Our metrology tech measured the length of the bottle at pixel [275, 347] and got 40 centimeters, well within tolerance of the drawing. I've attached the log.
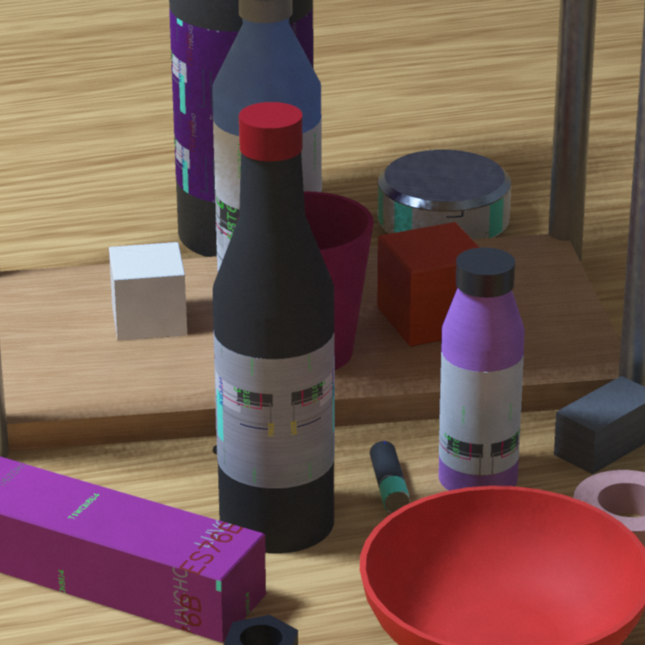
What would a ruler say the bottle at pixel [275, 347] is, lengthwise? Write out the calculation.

Physical size = 40.0 cm (given)
Answer: 40.0 cm
